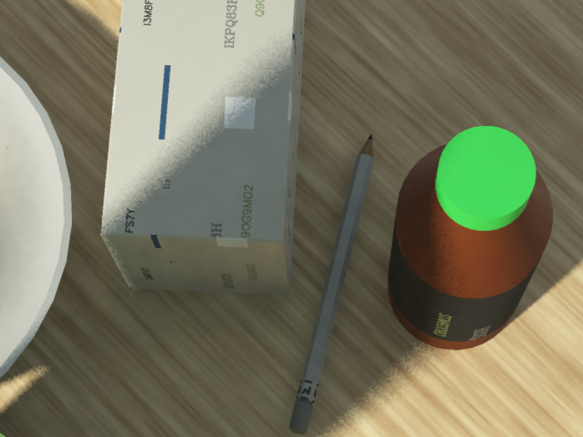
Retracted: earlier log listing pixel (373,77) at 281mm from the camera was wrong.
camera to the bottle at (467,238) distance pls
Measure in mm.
450 mm
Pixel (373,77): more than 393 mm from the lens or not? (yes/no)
yes
